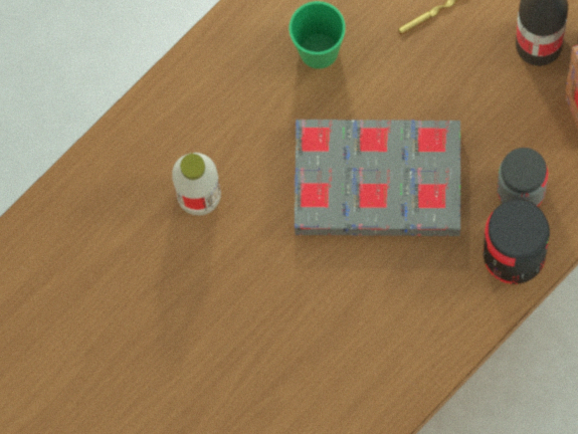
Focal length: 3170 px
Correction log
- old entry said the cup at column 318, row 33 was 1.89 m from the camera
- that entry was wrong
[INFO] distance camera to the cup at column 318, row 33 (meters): 4
